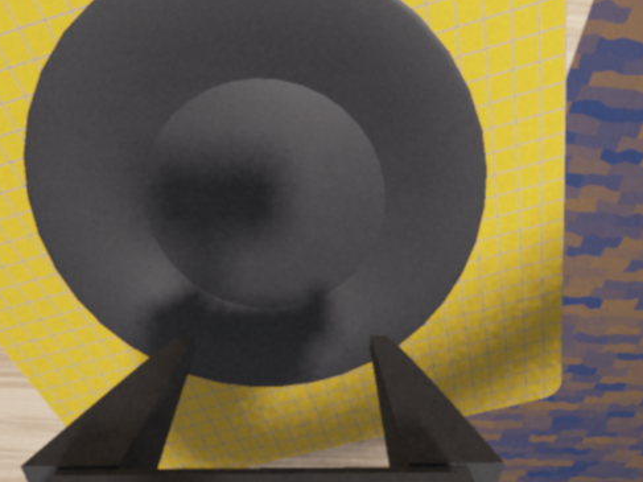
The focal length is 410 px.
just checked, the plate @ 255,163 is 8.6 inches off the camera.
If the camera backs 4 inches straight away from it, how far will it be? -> That would be 12.6 inches.
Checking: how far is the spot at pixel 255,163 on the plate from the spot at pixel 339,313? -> It comes to 4.2 inches.
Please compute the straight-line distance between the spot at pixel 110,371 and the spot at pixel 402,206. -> I get 8.8 inches.
